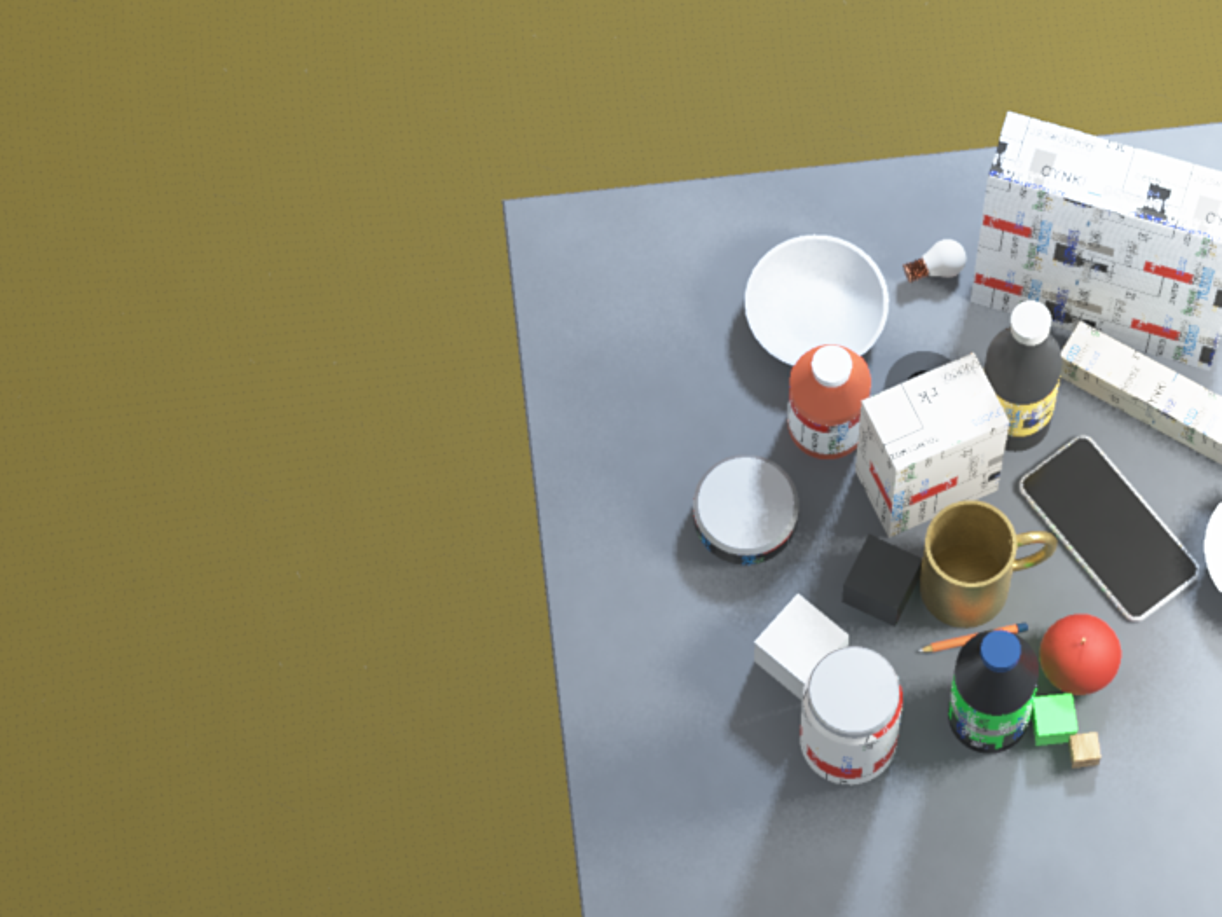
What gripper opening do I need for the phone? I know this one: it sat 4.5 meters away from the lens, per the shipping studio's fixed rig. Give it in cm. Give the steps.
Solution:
Distance ≈ 450.0 cm (from the question)
Opposite edges: (1076, 556), (1143, 500)
Apparent span = sqrt((1143 - 1076)^2 + (556 - 500)^2) = 87 px
Focal length ≈ 5530 px
Real span = distance * apparent span / focal length = 450.0 * 87 / 5530 = 7.1 cm
